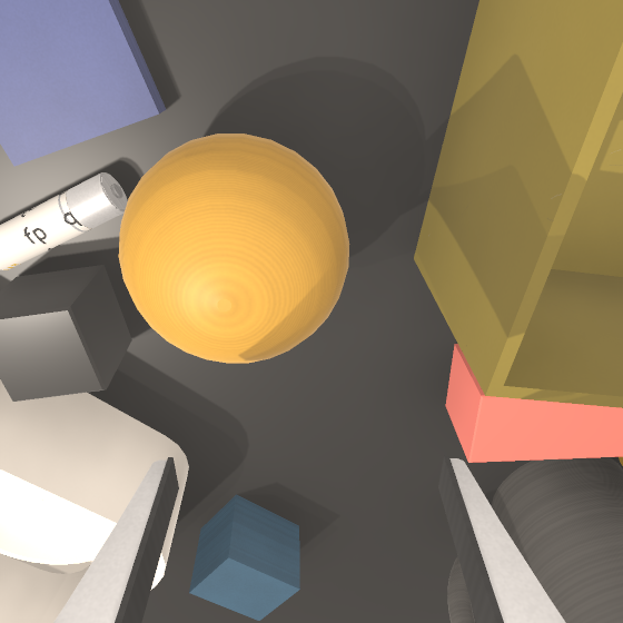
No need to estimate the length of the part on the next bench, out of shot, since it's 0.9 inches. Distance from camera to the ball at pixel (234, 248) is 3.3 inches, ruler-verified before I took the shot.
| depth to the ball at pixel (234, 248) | 3.3 inches |
